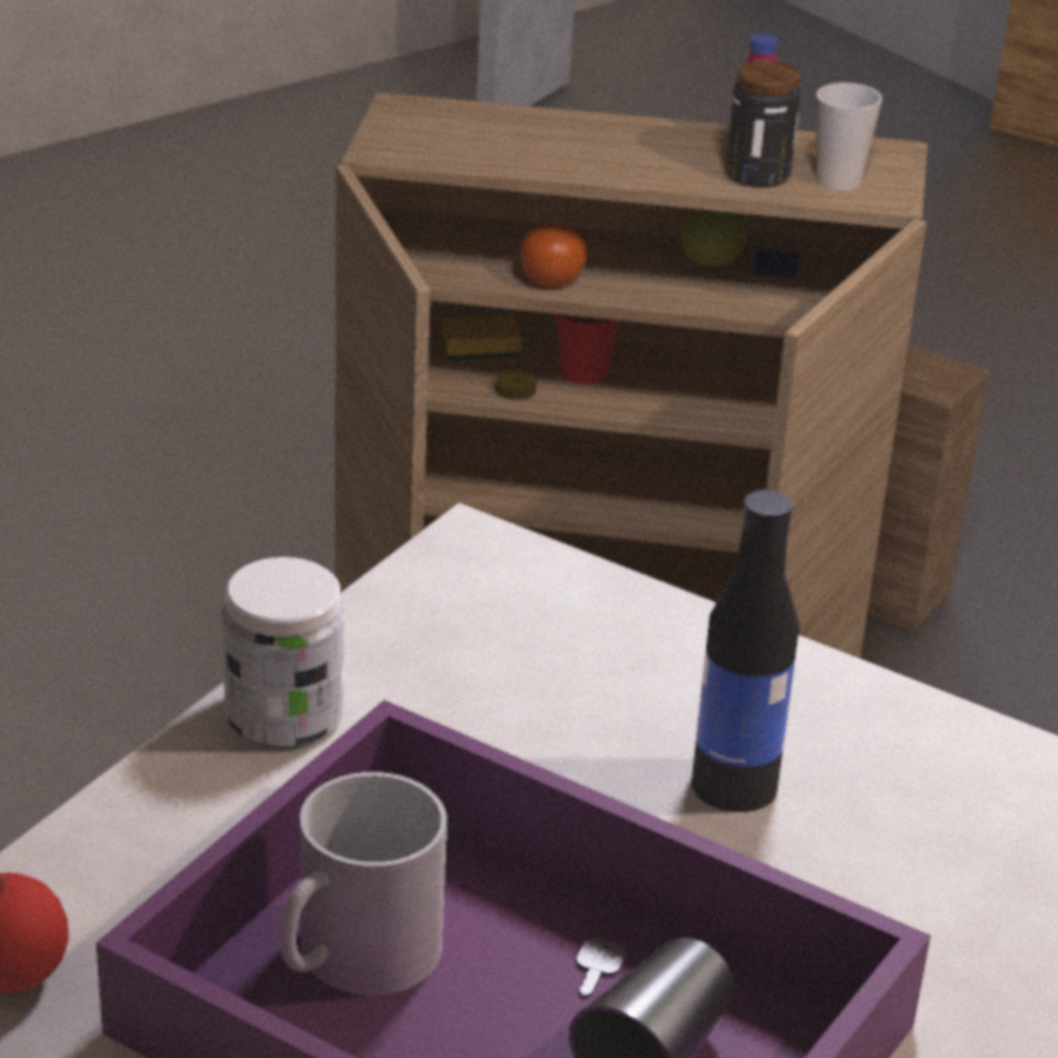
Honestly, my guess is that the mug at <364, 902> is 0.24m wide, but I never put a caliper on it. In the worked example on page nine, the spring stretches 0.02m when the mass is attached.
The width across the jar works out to 0.08m.
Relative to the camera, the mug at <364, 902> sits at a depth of 1.53m.
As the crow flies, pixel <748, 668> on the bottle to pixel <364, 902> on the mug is 0.31m.
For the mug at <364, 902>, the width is 0.09m.
